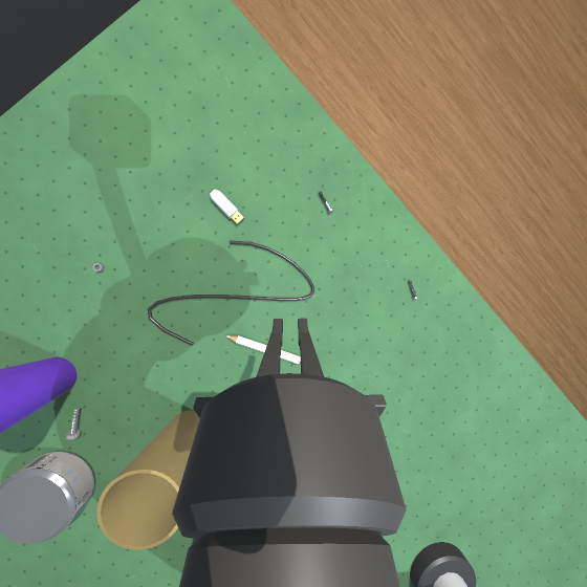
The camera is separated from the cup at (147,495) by 22 centimeters.
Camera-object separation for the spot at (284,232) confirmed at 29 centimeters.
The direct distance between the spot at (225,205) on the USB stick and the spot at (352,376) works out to 28 centimeters.
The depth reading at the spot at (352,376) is 30 centimeters.
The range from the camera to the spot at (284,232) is 29 centimeters.
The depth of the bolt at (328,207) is 29 centimeters.
